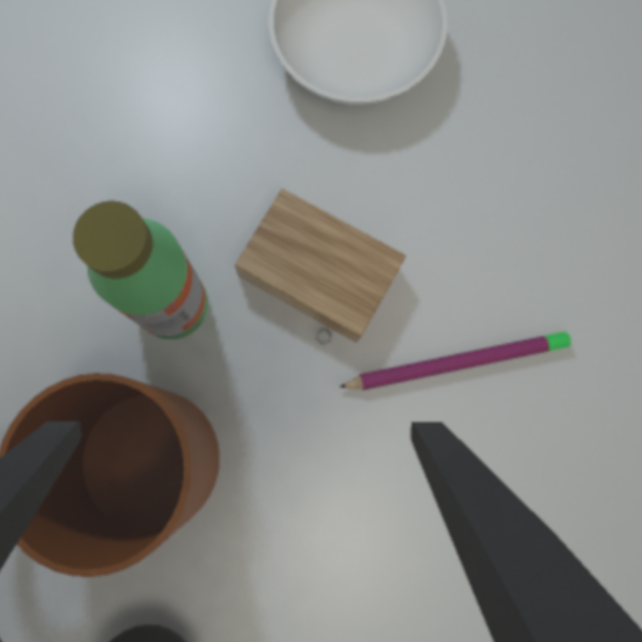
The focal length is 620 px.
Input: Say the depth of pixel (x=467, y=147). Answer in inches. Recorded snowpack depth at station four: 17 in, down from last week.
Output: Its depth is about 16.1 in.
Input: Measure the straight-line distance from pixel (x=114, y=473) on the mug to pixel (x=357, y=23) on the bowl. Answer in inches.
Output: Roughly 13 in.
